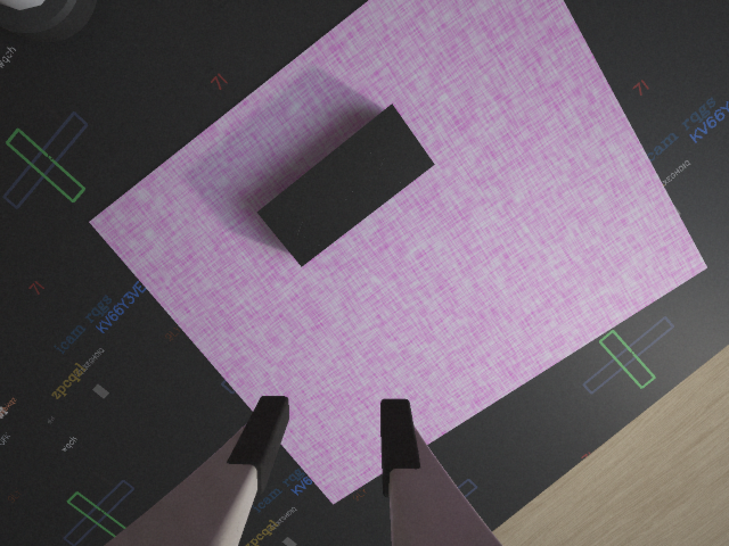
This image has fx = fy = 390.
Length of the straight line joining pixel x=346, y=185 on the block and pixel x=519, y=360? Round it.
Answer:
approx. 22 cm
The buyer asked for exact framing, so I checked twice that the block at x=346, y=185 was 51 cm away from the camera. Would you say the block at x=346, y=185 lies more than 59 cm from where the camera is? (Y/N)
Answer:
N
